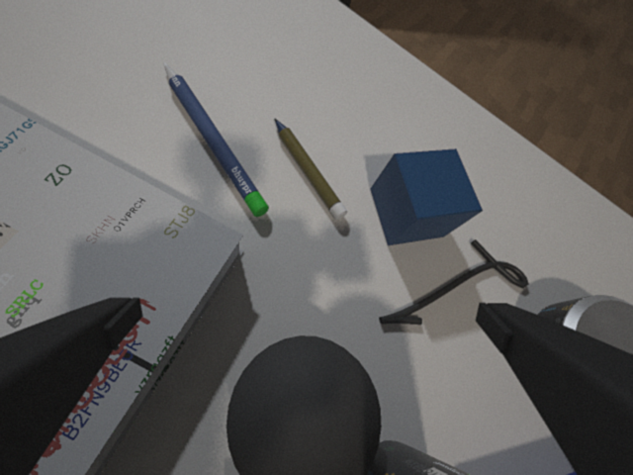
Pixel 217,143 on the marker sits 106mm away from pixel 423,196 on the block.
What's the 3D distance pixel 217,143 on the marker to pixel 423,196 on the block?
106mm.
